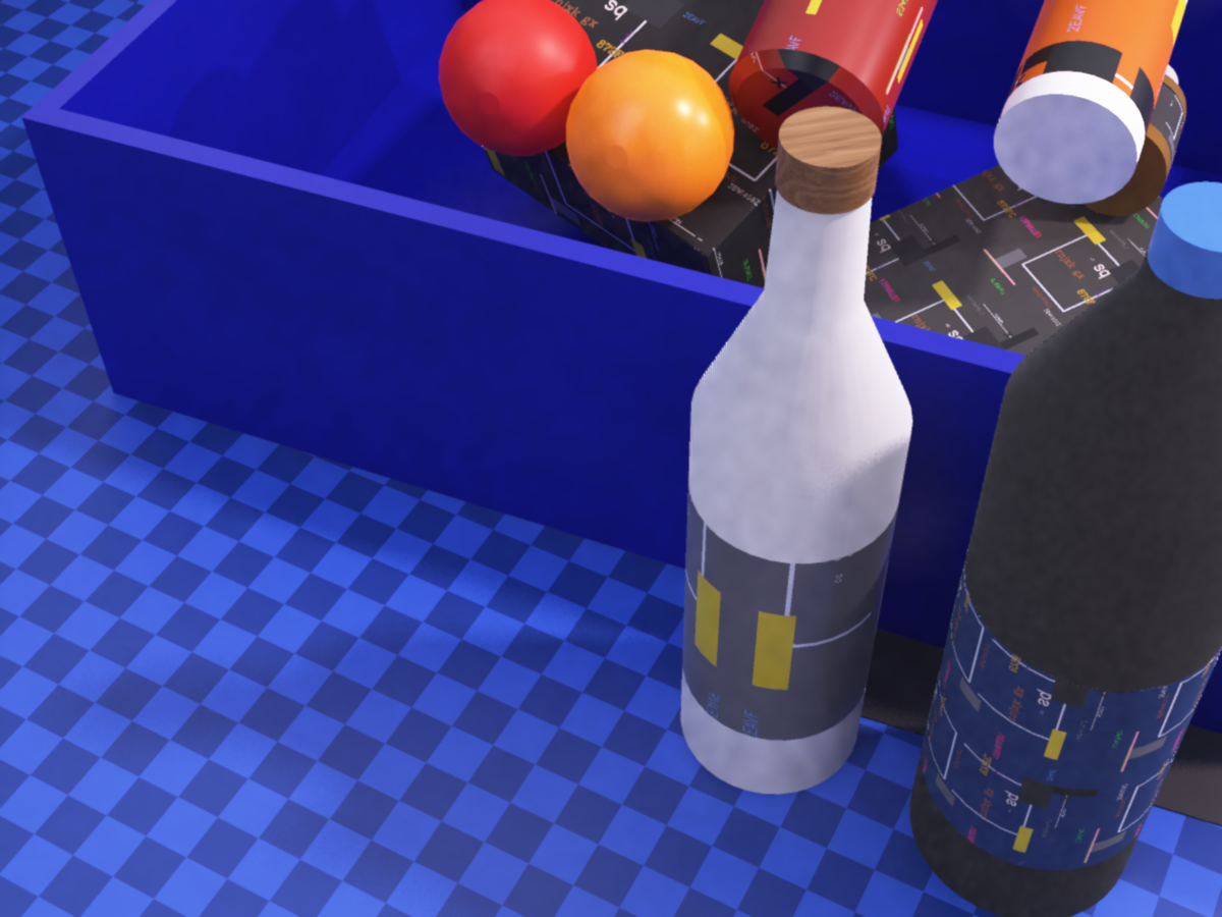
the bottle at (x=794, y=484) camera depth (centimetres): 53
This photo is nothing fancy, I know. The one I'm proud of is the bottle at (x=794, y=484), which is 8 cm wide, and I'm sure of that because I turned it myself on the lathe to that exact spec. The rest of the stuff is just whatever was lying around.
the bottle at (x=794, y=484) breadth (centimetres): 8
